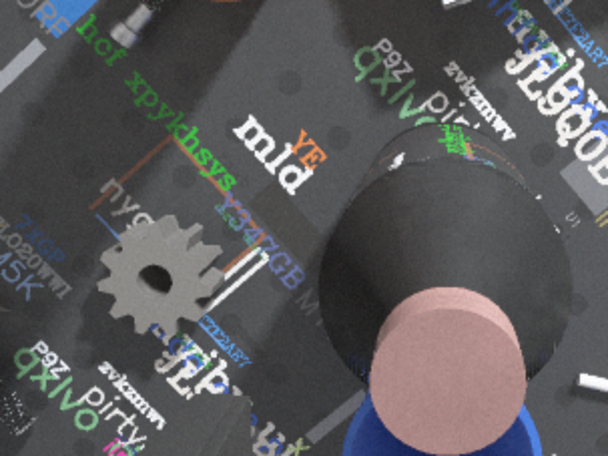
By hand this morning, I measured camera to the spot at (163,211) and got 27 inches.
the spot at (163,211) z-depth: 27 inches
